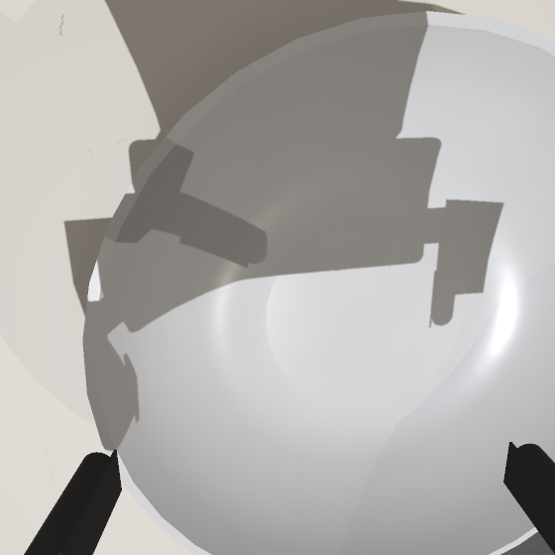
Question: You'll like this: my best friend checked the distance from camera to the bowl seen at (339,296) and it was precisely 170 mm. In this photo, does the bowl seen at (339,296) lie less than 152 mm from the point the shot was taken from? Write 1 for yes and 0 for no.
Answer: 0

